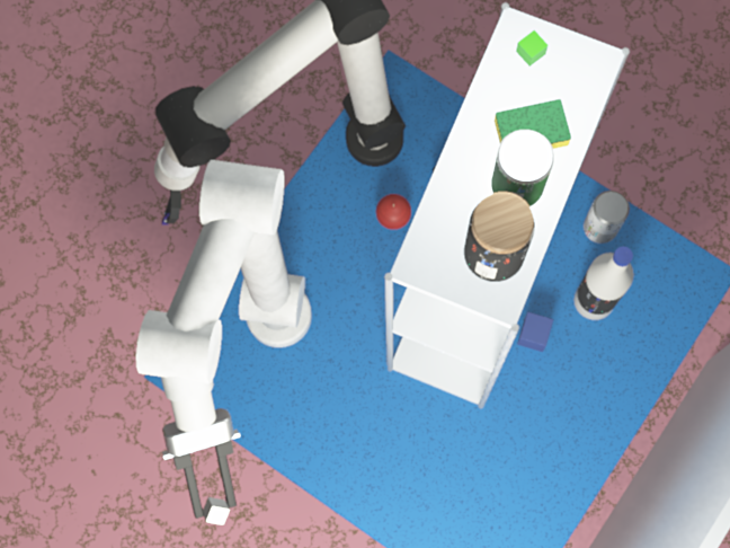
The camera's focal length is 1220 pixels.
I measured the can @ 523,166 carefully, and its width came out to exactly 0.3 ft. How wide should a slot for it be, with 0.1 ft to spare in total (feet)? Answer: 0.4 ft
